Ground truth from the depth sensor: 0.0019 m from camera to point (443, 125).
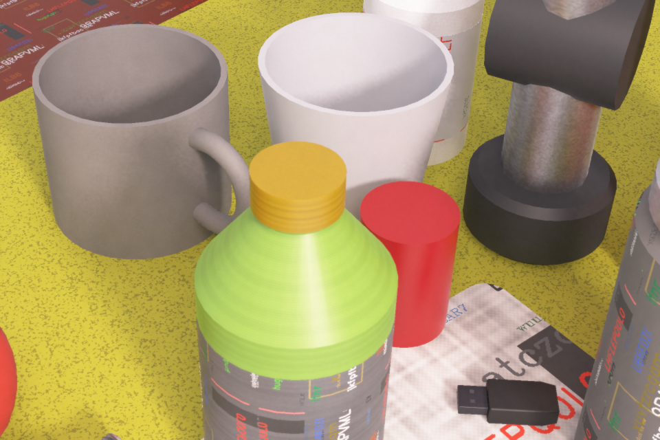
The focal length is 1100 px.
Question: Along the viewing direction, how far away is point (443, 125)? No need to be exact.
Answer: I think there's been a mix-up: it looks like 0.57 m, not 0.0019 m.

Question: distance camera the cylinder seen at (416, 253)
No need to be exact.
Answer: 0.44 m

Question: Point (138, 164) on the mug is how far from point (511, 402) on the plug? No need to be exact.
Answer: 0.19 m

